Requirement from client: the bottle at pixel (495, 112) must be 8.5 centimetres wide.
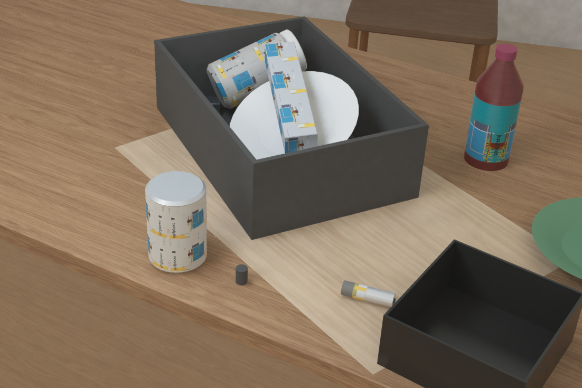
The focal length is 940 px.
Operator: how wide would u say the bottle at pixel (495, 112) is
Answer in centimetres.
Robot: 6.7 centimetres
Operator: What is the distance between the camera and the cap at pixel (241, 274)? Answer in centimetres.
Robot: 115.6 centimetres
